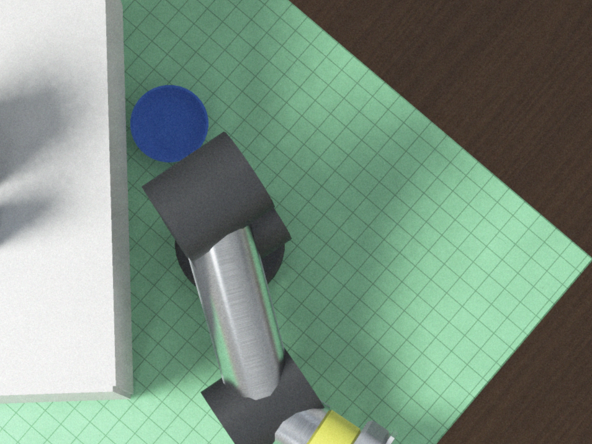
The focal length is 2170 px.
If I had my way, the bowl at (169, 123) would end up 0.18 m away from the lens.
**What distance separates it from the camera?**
2.71 m

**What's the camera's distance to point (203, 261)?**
2.44 m

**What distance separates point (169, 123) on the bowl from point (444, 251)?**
0.38 m

